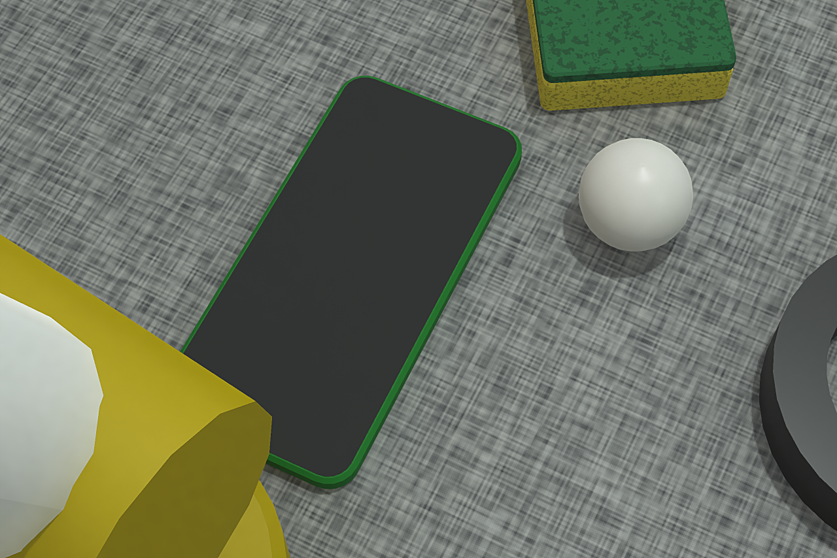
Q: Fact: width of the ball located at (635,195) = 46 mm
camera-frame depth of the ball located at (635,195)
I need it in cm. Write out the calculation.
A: Actual size ≈ 4.6 cm (as stated)
Edge pixels: (579, 194), (692, 194)
Apparent size = 692 - 579 = 113 px
Focal length ≈ 1490 px
Distance from the camera = focal length × actual size / apparent size = 1490 × 4.6 / 113 = 60.7 cm
